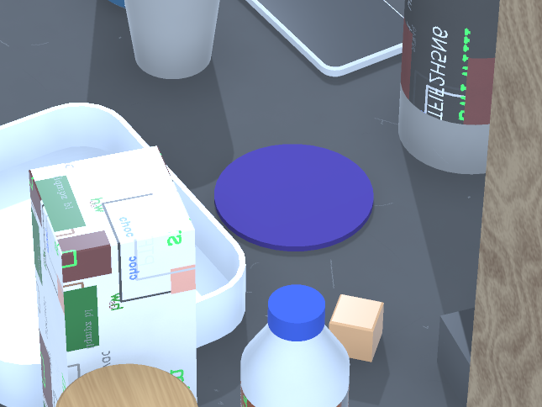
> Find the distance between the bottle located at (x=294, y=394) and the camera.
138.3 cm.
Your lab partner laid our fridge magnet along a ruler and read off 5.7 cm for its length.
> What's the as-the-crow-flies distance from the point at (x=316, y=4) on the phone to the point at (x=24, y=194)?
27.1 cm.
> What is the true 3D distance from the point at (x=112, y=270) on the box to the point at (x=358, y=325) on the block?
22.7 cm.
